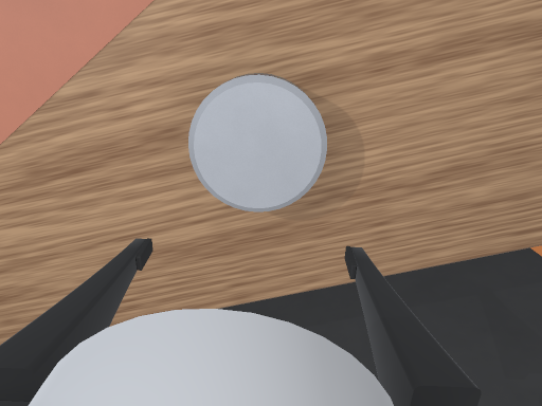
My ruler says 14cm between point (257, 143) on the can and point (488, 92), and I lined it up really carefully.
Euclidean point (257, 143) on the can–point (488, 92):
14cm
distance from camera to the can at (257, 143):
21cm
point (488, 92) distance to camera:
24cm
